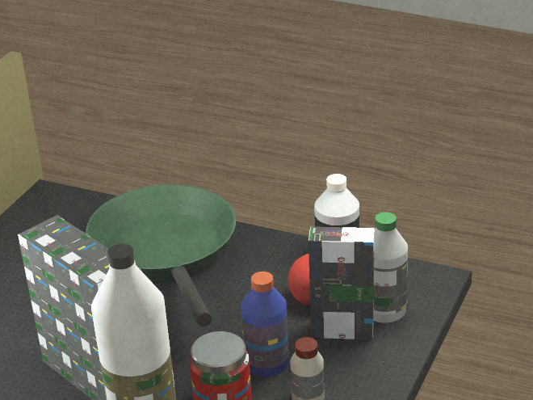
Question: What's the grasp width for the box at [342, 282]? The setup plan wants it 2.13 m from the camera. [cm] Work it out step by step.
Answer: Depth ≈ 170.2 cm
Edge pixels: (309, 282), (373, 283)
Span in the image = sqrt((373 - 309)^2 + (283 - 282)^2) = 64 px
Focal length ≈ 1210 px
Physical span = depth * span in the image / focal length = 170.2 * 64 / 1210 = 9.0 cm
